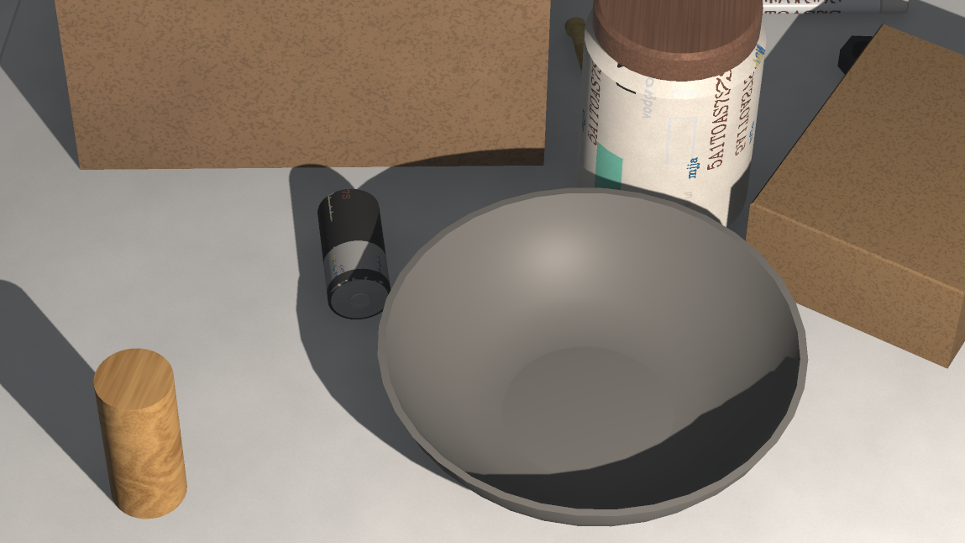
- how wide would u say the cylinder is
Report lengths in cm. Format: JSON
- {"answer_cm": 2.9}
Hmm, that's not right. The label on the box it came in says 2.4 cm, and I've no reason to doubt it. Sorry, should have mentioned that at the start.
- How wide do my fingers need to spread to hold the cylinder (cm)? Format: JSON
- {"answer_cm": 2.4}
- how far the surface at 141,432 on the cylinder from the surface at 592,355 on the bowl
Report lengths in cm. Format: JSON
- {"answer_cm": 16.3}
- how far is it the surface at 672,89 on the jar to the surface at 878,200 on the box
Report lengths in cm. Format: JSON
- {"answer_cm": 8.3}
